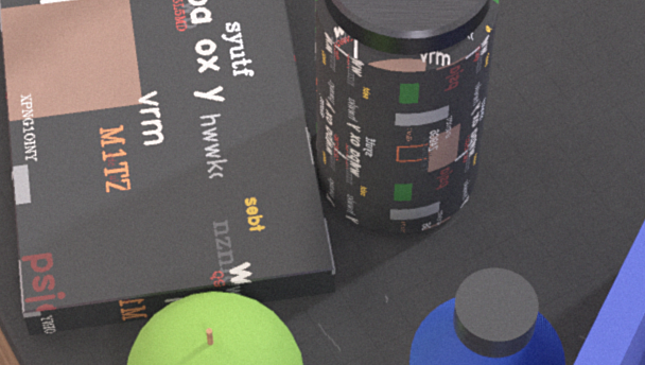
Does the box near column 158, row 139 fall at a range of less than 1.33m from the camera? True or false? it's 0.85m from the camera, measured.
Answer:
True
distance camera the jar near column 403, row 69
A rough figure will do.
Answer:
The depth is 0.73m.
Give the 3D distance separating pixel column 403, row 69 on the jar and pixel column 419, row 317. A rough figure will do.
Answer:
Straight line: 0.14m.
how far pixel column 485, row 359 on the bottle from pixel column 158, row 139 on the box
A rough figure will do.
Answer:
I get 0.25m.
